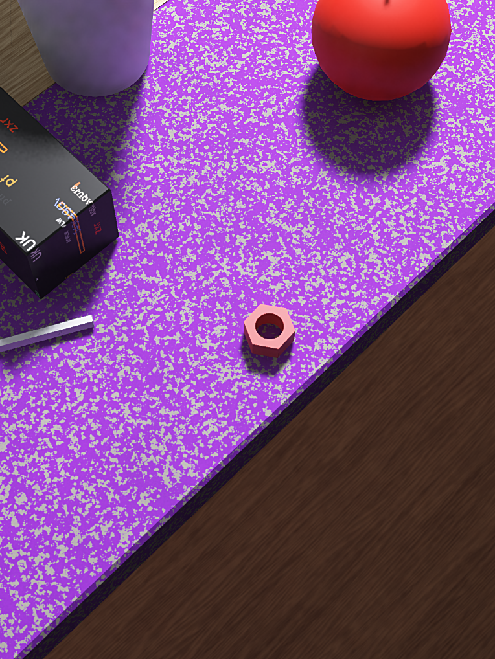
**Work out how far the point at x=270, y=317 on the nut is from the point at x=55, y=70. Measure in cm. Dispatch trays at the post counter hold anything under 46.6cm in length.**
15.8cm

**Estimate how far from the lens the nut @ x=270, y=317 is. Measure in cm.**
50.6cm

